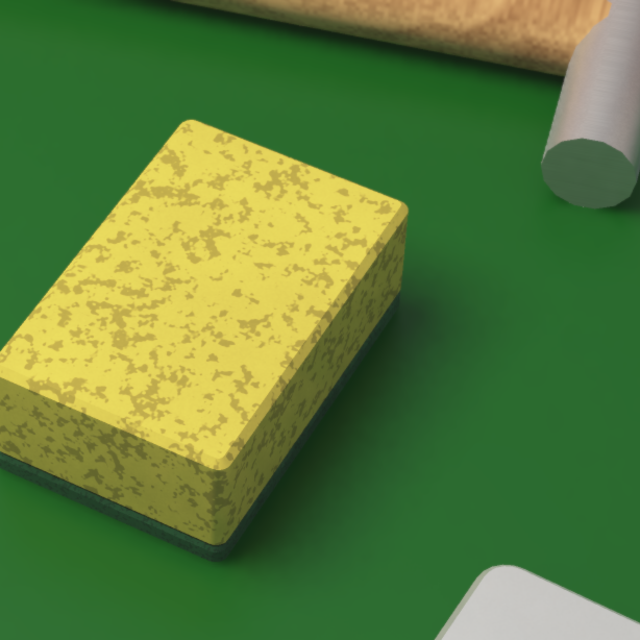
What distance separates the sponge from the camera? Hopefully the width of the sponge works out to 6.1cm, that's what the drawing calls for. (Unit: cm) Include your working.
Physical span ~ 7.7 cm
Edge pixels: (79, 251), (321, 417)
Span in pixels = sqrt((321 - 79)**2 + (417 - 251)**2) = 293 px
Focal length ~ 3160 px
Distance from the camera = focal length * physical span / span in pixels = 3160 * 7.7 / 293 = 83.0 cm
